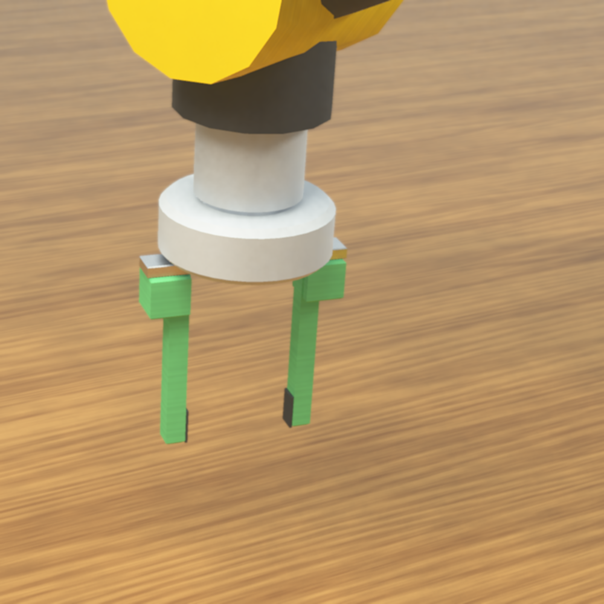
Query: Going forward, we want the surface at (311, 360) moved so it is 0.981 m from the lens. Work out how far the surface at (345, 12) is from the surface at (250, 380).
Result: About 0.463 m.
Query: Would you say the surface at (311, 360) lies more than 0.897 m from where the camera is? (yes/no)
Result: No.
